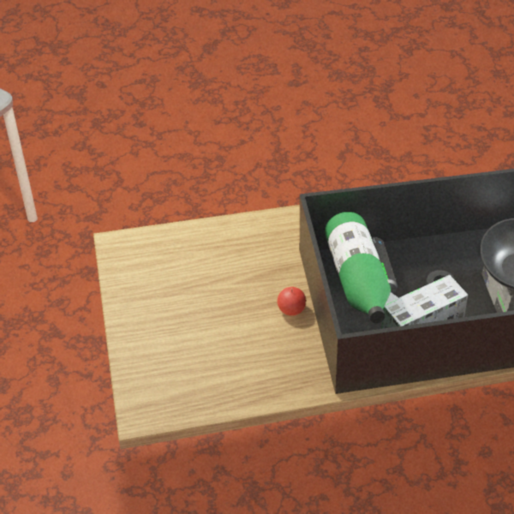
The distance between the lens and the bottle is 2.26 meters.
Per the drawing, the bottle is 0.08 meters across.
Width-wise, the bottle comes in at 0.08 meters.
